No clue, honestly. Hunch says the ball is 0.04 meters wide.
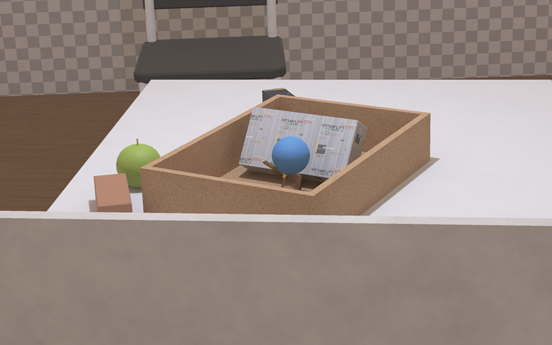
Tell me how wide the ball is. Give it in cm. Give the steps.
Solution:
Depth ≈ 171.5 cm
Edge pixels: (271, 155), (309, 155)
Apparent span = 309 - 271 = 38 px
Focal length ≈ 1250 px
Real span = depth × apparent span / focal length = 171.5 × 38 / 1250 = 5.2 cm
